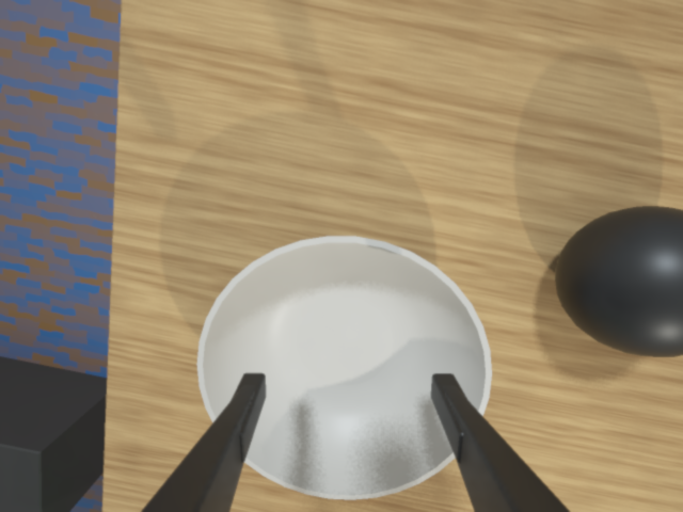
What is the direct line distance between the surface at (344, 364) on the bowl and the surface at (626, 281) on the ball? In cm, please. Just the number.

15.2

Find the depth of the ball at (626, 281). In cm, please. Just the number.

14.5

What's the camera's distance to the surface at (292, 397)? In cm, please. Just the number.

22.3

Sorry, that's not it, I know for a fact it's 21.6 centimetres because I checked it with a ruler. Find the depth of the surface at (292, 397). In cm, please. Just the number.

21.6

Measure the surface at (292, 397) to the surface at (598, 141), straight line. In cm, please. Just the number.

22.5

